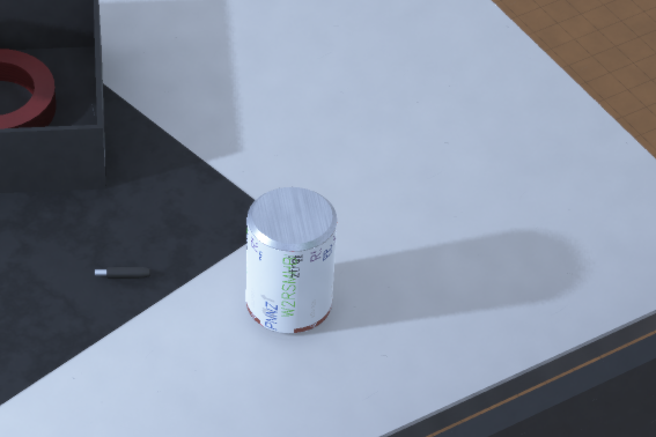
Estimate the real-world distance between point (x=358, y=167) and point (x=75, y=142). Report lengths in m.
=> 0.26
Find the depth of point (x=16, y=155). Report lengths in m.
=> 1.79
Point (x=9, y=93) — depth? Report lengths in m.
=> 1.91
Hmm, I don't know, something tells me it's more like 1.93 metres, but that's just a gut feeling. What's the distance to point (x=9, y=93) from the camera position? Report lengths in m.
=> 1.91
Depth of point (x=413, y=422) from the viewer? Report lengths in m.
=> 1.65
